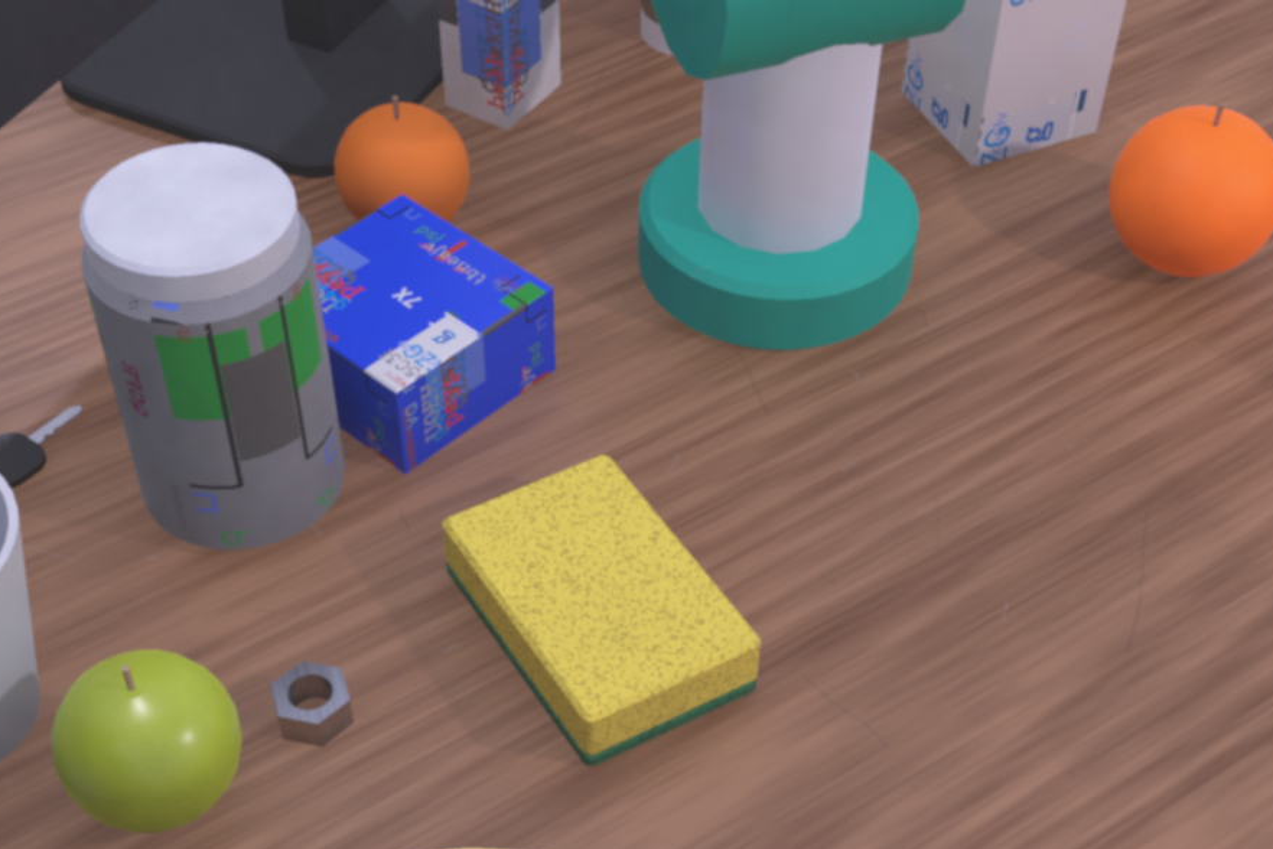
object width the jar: 7.7 centimetres
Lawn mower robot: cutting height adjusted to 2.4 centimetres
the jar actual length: 14.9 centimetres
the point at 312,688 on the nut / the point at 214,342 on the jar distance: 12.6 centimetres
